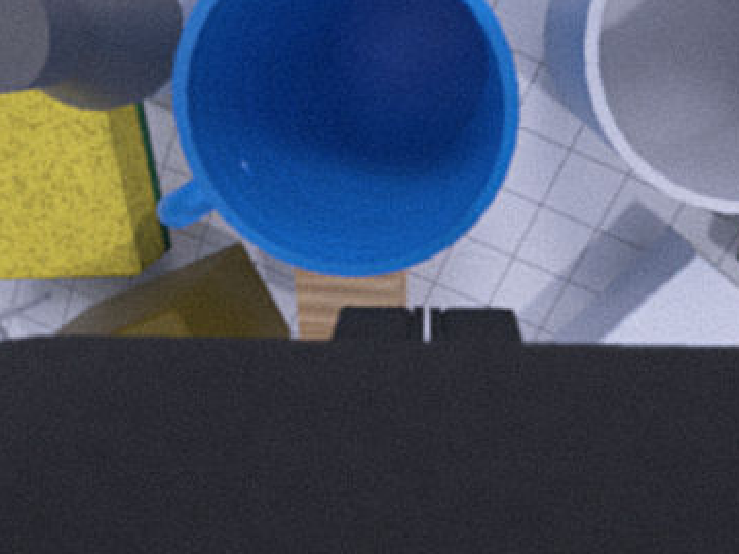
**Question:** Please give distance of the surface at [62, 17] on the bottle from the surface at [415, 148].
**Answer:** about 13.2 cm

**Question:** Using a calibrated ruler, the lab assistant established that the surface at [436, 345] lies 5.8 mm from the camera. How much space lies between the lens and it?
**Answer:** About 5.8 cm, going by the photo. Is 5.8 mm a typo?

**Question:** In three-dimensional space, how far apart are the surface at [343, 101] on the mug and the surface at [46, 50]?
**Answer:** about 11.7 cm

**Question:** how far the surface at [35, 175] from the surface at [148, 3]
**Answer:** about 11.2 cm

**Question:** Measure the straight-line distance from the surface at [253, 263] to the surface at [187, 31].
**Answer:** about 15.4 cm

